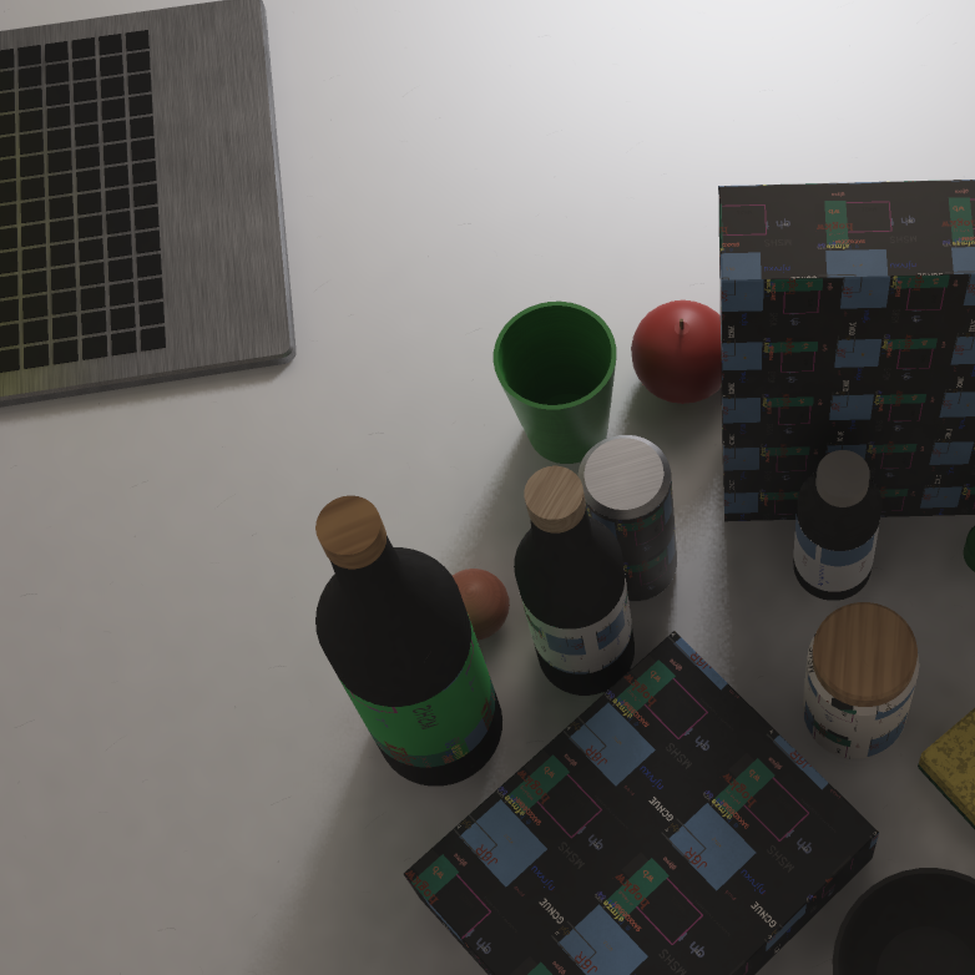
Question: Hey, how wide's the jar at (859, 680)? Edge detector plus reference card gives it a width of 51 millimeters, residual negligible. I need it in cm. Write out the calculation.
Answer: True size = 5.1 cm, as given
No estimate is needed, so the answer is 5.1 cm.
